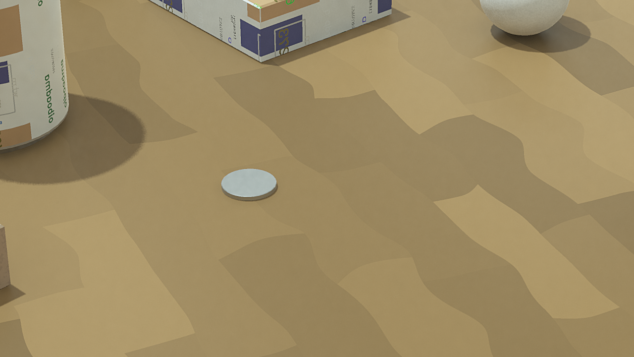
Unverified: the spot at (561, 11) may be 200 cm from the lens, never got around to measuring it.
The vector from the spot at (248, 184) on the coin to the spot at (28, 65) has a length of 9.6 cm.
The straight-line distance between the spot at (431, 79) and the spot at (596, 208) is 11.9 cm.
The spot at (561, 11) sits 81.1 cm from the camera.
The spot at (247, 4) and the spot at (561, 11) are 13.4 cm apart.
